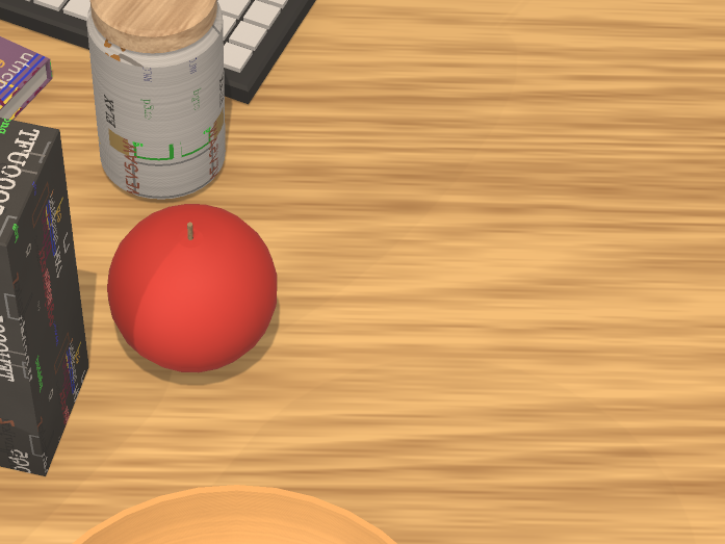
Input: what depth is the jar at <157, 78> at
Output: The camera is separated from the jar at <157, 78> by 890 mm.
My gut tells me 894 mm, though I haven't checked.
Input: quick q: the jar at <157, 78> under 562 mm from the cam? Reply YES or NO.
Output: NO
